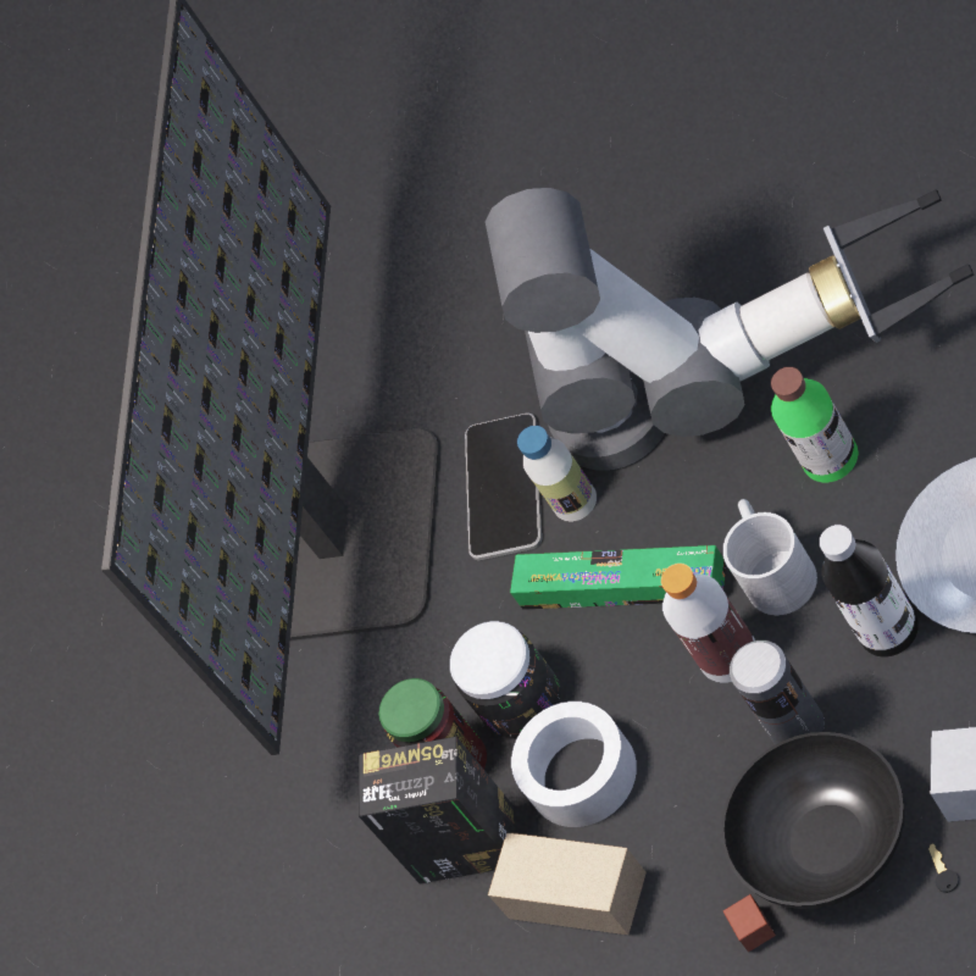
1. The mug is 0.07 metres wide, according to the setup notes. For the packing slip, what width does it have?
0.07 metres.
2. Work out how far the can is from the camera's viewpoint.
About 3.79 metres.
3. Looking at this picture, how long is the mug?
About 0.1 metres.
